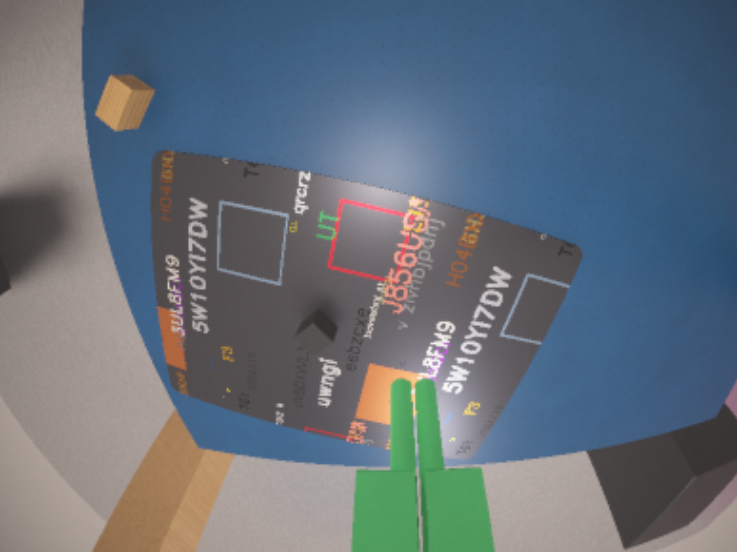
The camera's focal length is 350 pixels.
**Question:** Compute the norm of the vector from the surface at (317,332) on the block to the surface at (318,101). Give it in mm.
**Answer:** 168 mm

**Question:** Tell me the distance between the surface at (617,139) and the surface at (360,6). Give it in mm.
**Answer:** 206 mm

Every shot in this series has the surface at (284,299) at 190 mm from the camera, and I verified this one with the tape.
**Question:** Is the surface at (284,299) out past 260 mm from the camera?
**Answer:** no

